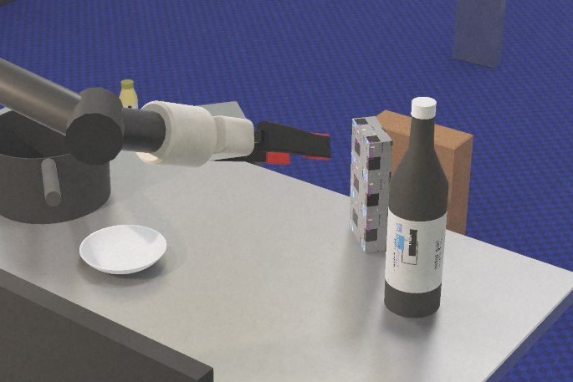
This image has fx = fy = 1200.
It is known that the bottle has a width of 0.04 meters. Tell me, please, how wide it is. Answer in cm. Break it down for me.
Physical span = 4.0 cm (from the question)
Answer: 4.0 cm
